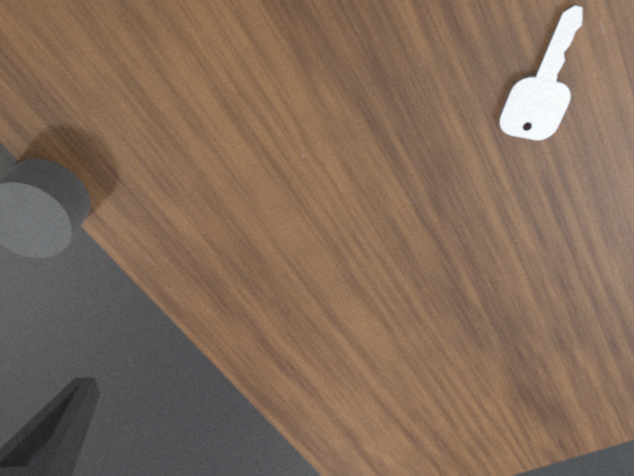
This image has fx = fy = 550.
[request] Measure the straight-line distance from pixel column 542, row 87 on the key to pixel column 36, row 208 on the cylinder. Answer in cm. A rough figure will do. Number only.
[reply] 21
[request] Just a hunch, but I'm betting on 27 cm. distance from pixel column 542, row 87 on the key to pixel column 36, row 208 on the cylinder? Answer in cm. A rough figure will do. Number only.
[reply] 21
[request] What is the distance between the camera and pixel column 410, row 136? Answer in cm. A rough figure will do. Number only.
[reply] 22
